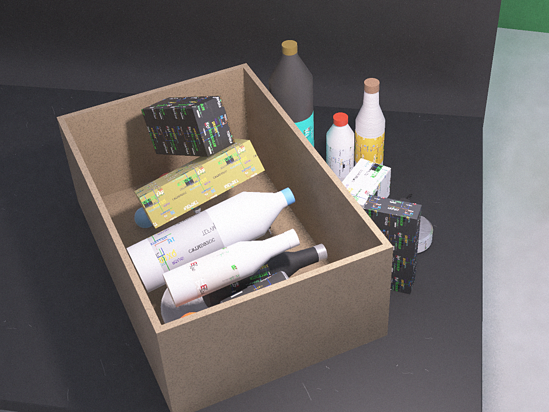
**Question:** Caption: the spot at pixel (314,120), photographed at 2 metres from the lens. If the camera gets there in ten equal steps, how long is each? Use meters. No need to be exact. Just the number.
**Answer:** 0.2

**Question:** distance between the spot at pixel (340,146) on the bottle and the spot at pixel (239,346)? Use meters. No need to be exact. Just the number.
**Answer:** 0.5

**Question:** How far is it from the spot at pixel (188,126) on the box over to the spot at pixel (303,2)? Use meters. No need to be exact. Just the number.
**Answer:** 0.5

